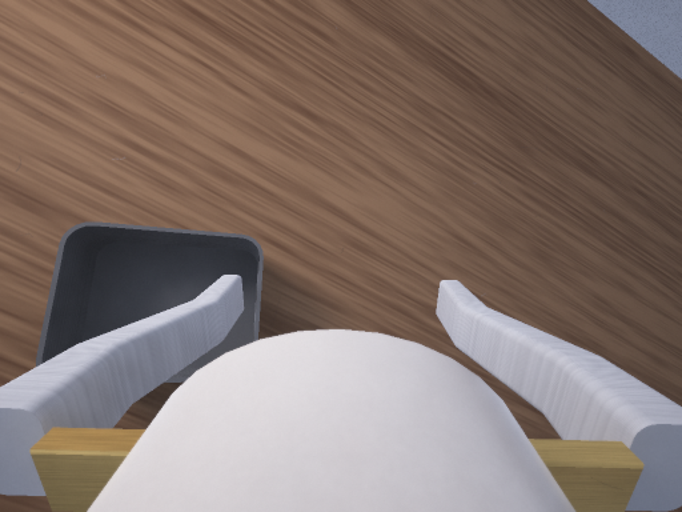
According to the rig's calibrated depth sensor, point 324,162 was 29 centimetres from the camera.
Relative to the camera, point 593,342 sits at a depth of 34 centimetres.
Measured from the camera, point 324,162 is 29 centimetres away.
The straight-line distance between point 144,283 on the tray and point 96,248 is 4 centimetres.
